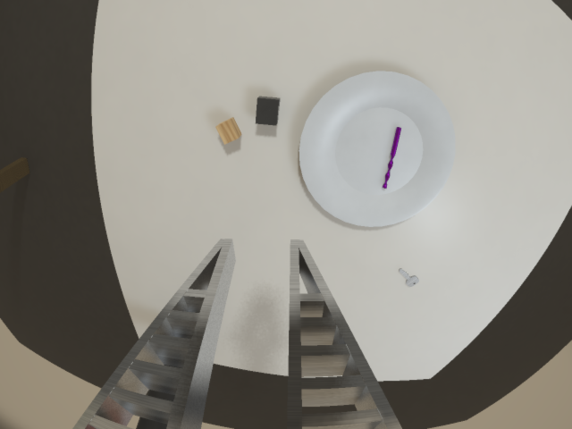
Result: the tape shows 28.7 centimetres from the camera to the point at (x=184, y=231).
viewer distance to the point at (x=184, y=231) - 28.7 centimetres
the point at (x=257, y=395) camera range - 172.2 centimetres
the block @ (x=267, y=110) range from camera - 20.5 centimetres
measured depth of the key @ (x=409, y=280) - 30.7 centimetres
